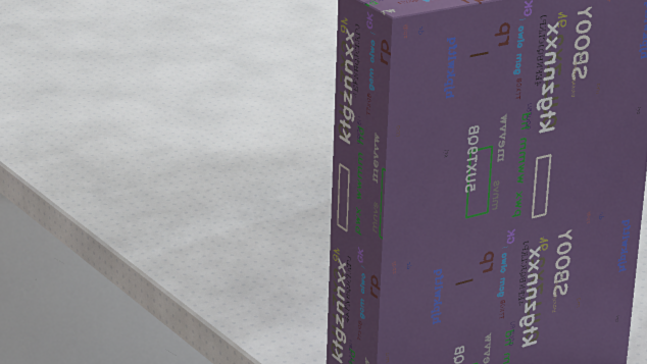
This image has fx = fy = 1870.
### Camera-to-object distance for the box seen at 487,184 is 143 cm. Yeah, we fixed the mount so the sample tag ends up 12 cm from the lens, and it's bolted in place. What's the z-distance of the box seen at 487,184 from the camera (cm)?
143

